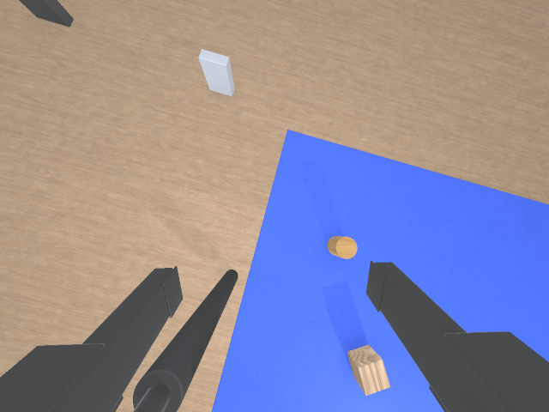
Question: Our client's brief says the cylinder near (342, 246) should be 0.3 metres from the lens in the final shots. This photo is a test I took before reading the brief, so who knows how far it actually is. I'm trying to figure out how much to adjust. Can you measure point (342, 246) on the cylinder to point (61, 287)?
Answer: 1.74 metres

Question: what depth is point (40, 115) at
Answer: 1.34 metres

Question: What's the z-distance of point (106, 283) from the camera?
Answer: 1.24 metres

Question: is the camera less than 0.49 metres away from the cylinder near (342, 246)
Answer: yes

